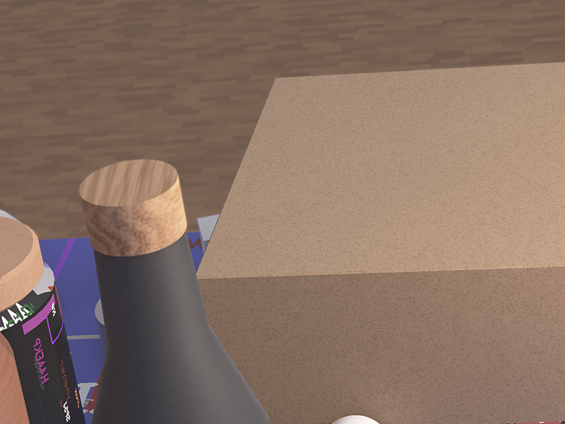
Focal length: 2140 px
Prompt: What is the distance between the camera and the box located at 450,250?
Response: Estimated at 86.3 cm.

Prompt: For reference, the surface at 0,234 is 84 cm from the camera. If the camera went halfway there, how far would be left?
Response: That comes to 42 cm.

